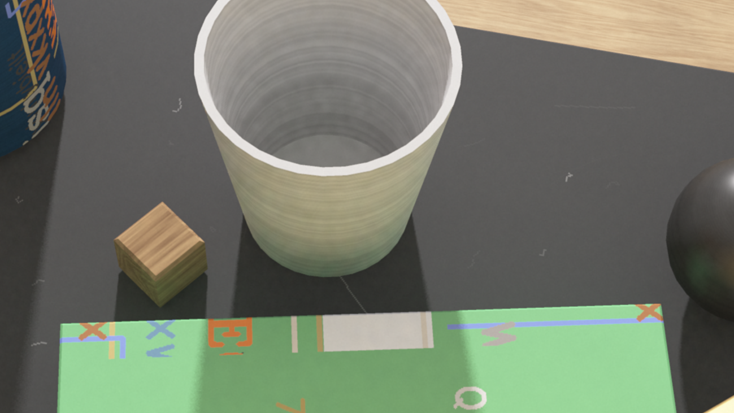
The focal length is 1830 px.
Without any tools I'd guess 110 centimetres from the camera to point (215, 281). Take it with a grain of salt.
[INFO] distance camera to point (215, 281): 63.6 centimetres
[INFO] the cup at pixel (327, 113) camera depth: 65.2 centimetres
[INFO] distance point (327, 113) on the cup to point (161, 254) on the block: 8.2 centimetres
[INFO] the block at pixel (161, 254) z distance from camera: 61.6 centimetres
